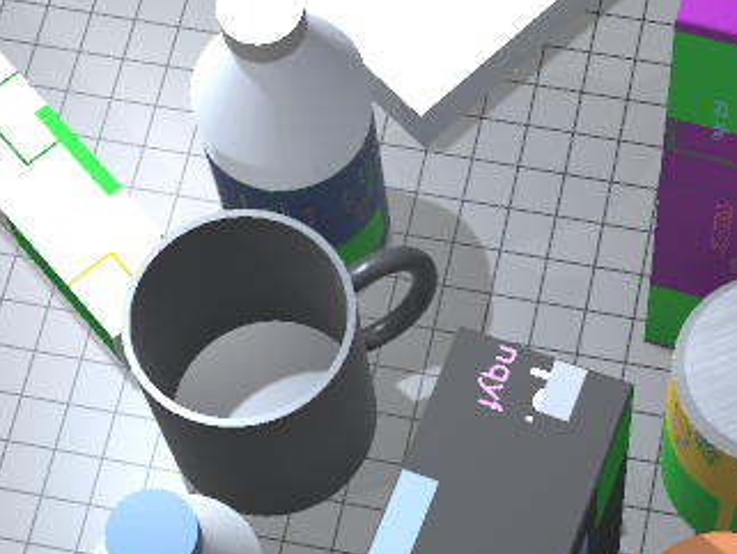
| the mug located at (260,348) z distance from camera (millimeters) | 914 |
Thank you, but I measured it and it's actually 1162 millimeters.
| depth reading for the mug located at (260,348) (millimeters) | 1162 |
